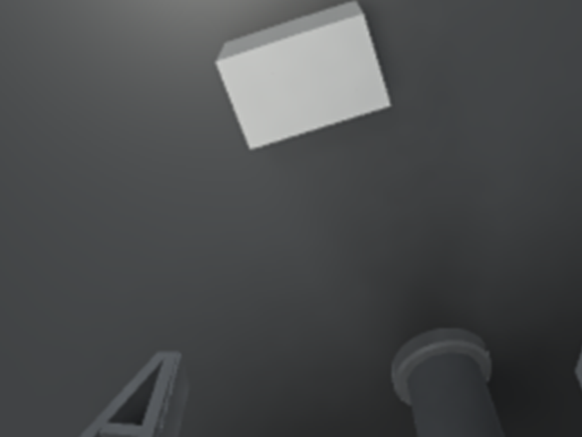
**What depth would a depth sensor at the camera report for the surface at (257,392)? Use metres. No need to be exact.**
0.55

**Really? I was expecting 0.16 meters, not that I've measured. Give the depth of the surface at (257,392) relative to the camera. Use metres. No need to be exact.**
0.55

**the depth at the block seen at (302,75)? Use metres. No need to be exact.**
0.35

